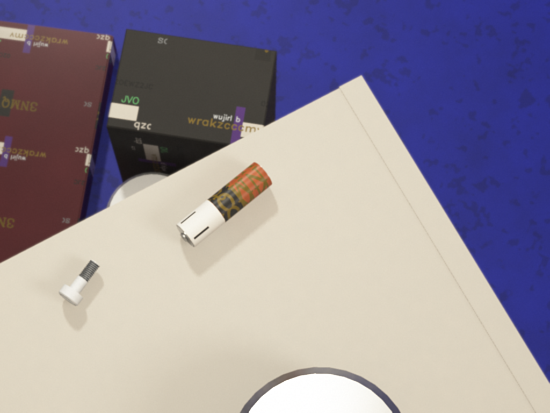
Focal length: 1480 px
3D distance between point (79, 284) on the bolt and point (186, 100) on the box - 21.3cm.
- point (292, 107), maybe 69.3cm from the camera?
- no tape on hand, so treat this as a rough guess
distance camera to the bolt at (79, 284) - 71.1cm.
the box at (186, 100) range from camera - 89.4cm.
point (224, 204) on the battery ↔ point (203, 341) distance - 6.7cm.
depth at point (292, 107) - 108.4cm.
